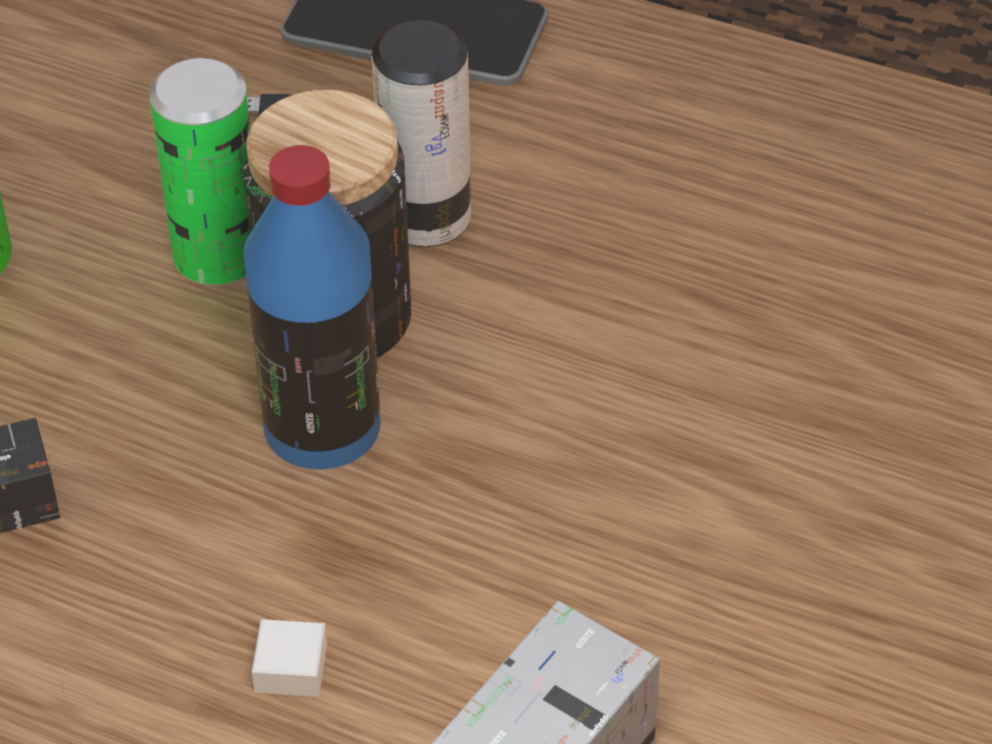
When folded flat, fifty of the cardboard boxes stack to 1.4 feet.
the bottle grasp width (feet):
0.2
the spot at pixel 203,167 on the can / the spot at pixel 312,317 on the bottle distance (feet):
0.5
